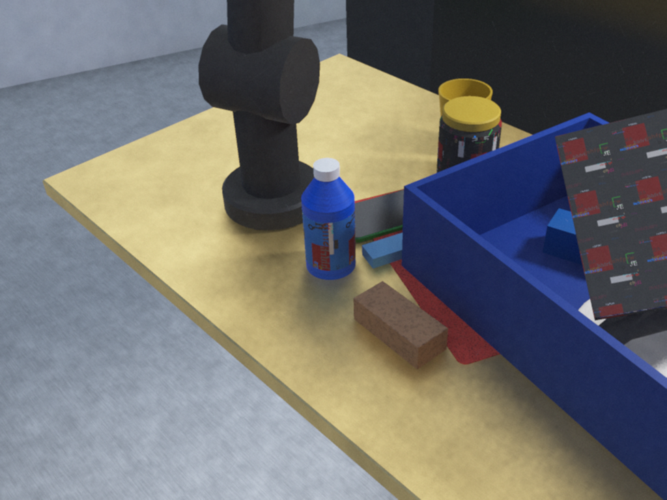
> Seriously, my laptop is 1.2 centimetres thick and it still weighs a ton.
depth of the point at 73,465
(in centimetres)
186.2 centimetres
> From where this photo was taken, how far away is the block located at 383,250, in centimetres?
94.8 centimetres
